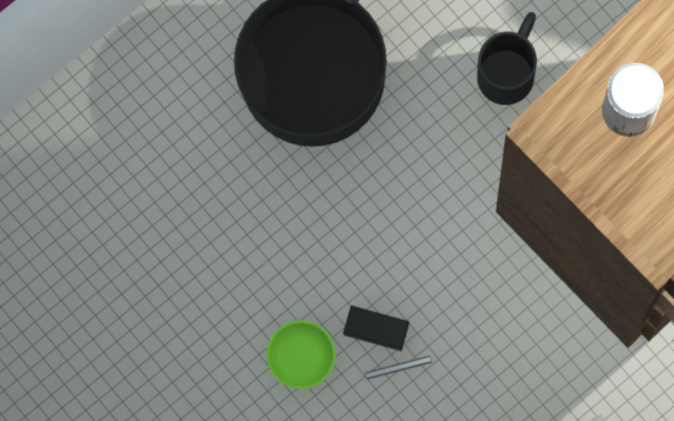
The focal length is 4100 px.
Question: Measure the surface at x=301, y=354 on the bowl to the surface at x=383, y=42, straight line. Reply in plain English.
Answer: The distance is about 36 centimeters.

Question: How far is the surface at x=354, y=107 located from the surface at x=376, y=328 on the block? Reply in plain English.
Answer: Just about 26 centimeters.

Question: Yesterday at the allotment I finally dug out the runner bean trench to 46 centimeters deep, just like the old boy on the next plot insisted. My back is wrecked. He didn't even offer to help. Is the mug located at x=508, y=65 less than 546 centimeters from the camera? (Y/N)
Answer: Y

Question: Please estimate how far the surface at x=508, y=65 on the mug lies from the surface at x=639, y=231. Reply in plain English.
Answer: Straight line: 66 centimeters.

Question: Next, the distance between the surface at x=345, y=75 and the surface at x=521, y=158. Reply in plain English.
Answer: approx 60 centimeters

